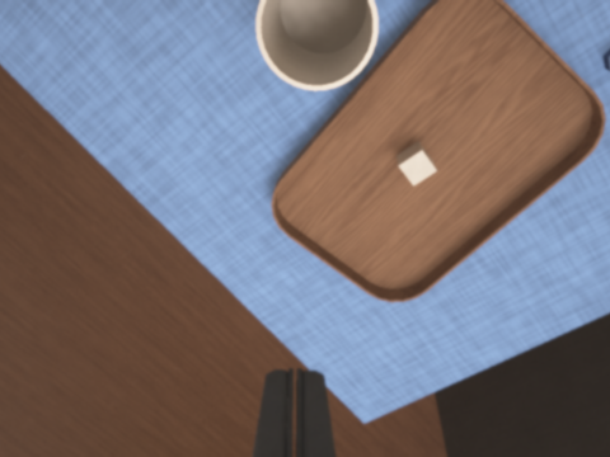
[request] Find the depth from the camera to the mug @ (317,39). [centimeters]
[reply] 40.5 centimetres.
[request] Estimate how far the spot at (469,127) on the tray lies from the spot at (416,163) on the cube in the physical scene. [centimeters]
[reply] 5.6 centimetres
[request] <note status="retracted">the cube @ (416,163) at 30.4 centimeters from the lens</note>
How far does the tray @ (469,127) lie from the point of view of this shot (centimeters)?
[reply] Around 43.3 centimetres.
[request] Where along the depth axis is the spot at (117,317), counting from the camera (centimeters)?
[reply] Estimated at 156.2 centimetres.
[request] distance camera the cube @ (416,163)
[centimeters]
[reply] Depth: 42.7 centimetres.
